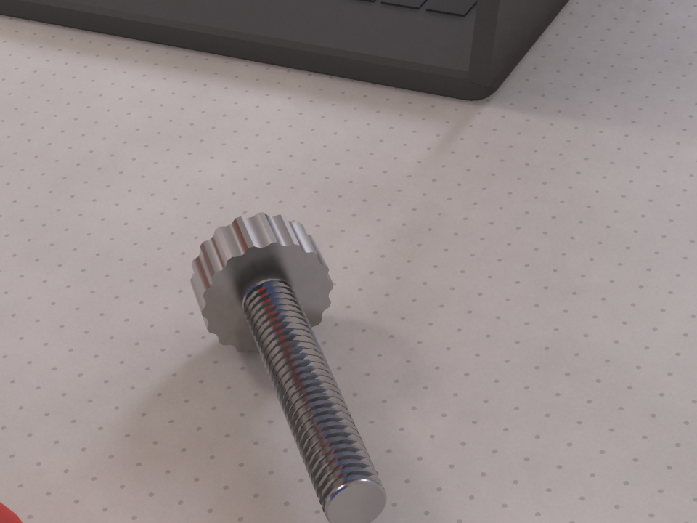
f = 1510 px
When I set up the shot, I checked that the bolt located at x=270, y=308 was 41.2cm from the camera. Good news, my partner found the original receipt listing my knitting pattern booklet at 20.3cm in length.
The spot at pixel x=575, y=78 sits 54.8cm from the camera.
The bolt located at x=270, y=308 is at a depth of 41.2cm.
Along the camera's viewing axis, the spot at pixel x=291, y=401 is 38.6cm out.
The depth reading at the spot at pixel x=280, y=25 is 57.5cm.
